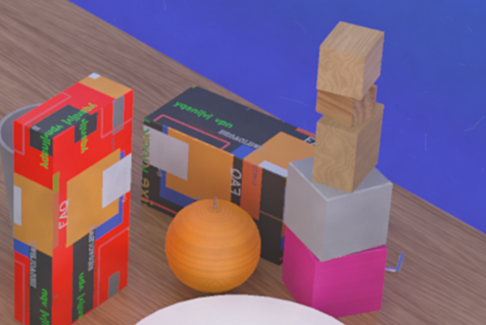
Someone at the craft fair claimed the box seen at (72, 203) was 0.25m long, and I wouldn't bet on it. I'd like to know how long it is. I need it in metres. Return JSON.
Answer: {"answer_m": 0.18}
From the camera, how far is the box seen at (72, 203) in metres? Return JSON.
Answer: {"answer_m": 1.57}
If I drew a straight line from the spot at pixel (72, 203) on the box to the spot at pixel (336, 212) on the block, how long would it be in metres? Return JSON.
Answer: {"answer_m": 0.19}
